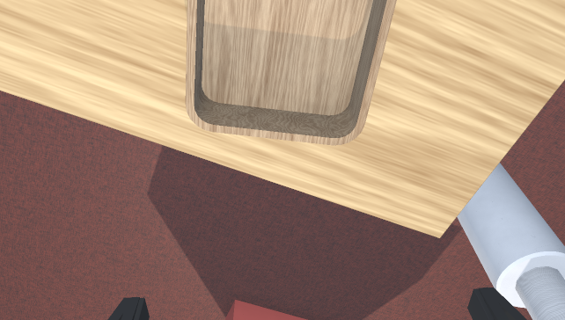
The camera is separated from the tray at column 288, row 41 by 38.8cm.
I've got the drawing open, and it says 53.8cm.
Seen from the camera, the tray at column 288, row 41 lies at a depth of 53.8cm.
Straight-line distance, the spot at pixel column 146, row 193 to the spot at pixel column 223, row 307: 80.1cm.
